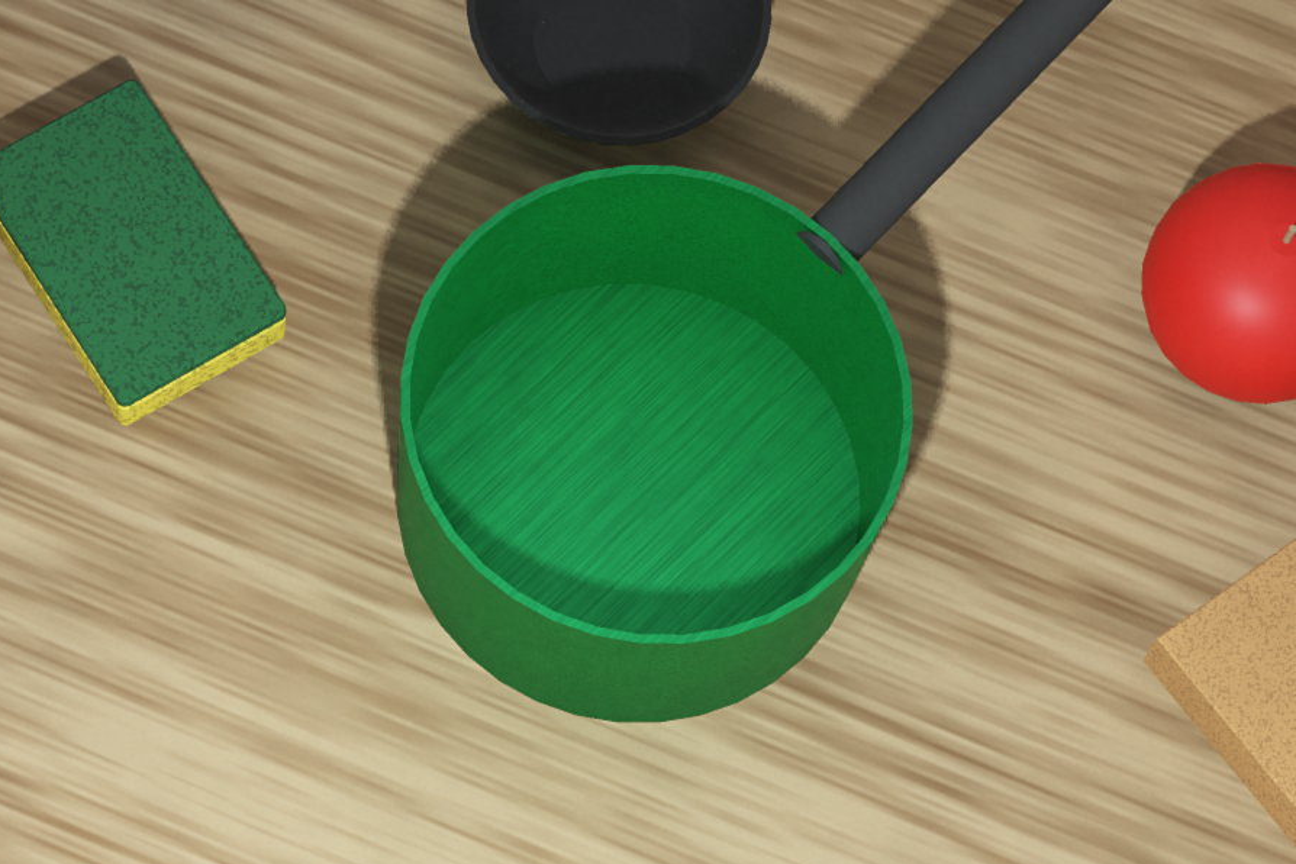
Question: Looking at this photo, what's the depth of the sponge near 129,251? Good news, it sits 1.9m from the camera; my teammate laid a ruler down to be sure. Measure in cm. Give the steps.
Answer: Depth ≈ 190.0 cm, as given
No estimate is needed, so the answer is 190.0 cm.
